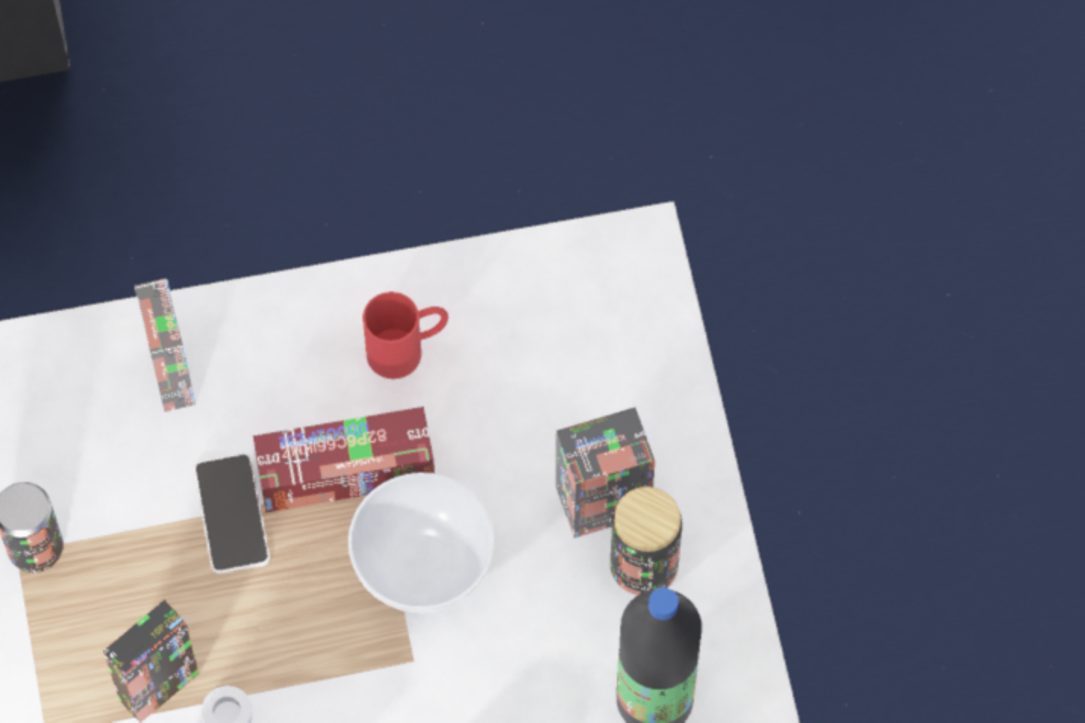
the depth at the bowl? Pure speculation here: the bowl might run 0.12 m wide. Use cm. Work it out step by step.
Physical span ≈ 16.4 cm
Edges: (349, 542), (493, 542)
Apparent span = 493 - 349 = 144 px
Focal length ≈ 3560 px
Distance from the camera = focal length · physical span / apparent span = 3560 · 16.4 / 144 = 405.4 cm
